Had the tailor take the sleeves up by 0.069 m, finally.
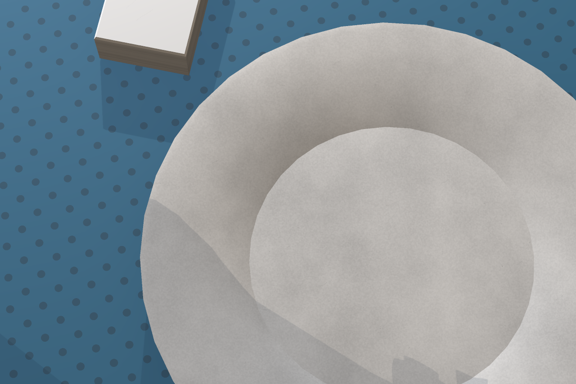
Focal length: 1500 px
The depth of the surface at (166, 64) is 0.66 m.
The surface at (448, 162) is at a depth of 0.65 m.
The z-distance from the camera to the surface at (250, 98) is 0.65 m.
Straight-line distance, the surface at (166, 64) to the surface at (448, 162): 0.131 m.
